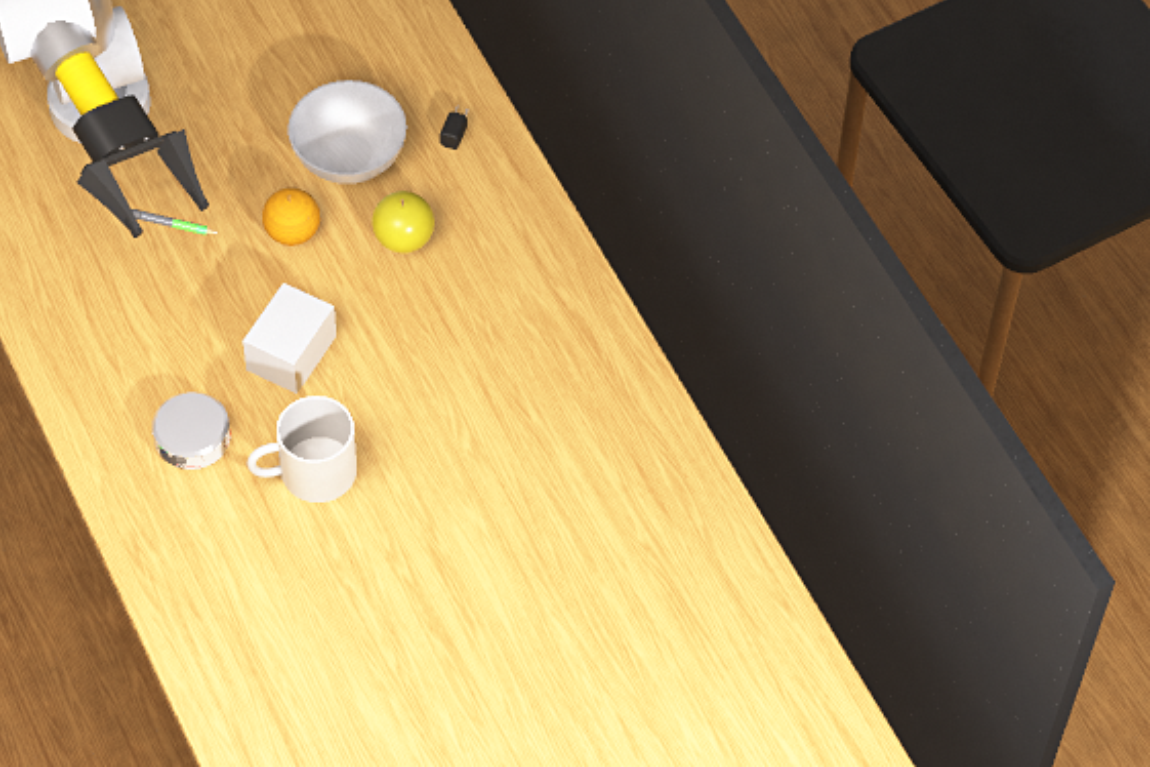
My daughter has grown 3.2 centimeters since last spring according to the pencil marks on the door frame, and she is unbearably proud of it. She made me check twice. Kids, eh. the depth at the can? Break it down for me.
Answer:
True size: about 8.4 cm
Edge pixels: (152, 430), (228, 430)
Apparent size = 228 - 152 = 76 px
Focal length: about 3110 px
Distance = focal length * true size / apparent size = 3110 * 8.4 / 76 = 343.7 cm
